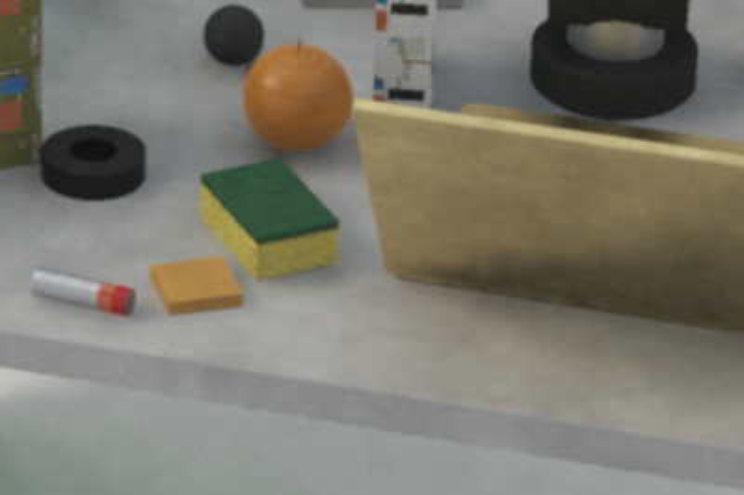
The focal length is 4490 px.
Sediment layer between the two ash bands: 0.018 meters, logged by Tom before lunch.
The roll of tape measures 0.07 meters across.
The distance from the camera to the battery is 2.84 meters.
